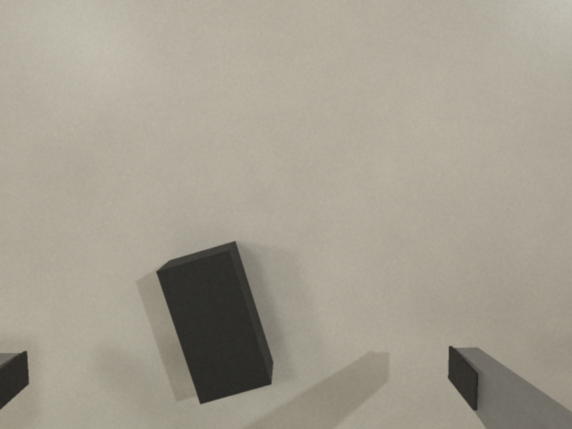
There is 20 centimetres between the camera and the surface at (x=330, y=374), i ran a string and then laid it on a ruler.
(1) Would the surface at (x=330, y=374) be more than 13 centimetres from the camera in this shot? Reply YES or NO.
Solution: YES.
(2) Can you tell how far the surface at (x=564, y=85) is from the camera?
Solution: About 19 centimetres.
